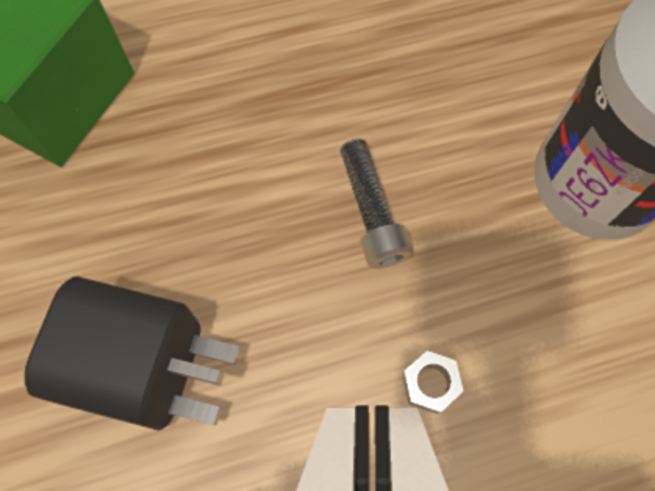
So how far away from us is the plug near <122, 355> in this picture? Around 21 centimeters
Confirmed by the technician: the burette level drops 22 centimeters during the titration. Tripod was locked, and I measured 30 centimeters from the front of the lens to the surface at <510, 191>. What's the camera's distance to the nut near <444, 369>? Around 26 centimeters
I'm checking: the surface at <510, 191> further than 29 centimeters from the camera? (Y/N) Y
